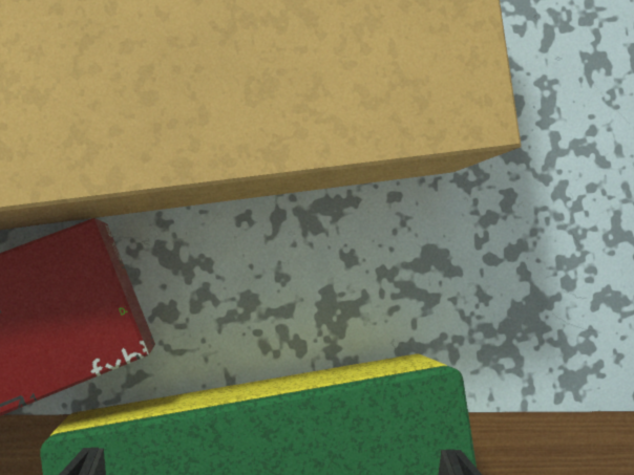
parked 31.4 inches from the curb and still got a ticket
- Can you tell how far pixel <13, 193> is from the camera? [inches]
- 5.6 inches
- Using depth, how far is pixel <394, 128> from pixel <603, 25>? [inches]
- 4.1 inches
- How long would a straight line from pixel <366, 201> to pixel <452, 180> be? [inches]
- 1.1 inches
